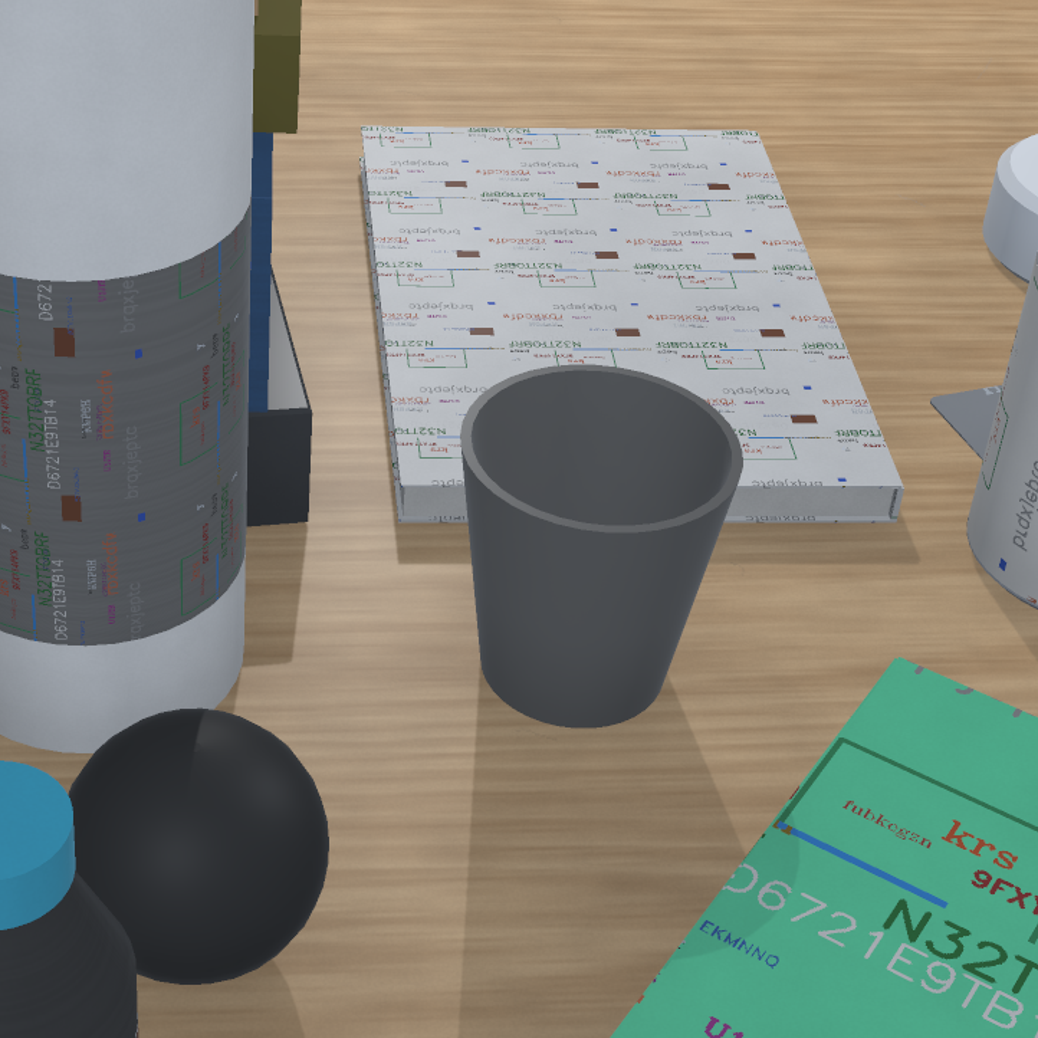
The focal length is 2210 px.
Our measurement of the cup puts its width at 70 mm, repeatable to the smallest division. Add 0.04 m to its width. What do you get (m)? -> 0.11 m
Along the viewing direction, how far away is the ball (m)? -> 0.531 m
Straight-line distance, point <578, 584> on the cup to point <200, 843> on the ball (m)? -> 0.14 m
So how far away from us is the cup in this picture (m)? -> 0.612 m
